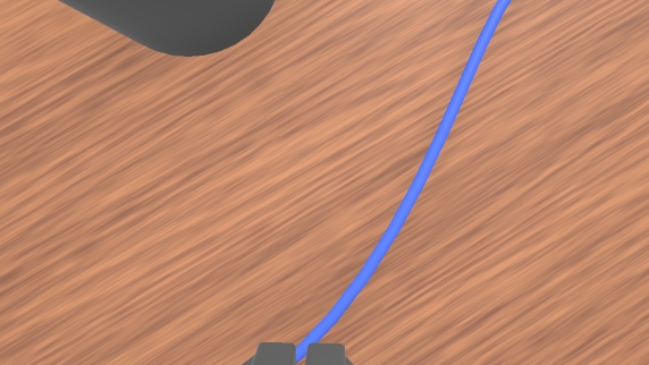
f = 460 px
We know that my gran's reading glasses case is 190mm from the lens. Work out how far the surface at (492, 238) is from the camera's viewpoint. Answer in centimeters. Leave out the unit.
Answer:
15.2
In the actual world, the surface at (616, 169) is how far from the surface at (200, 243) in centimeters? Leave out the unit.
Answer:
14.2
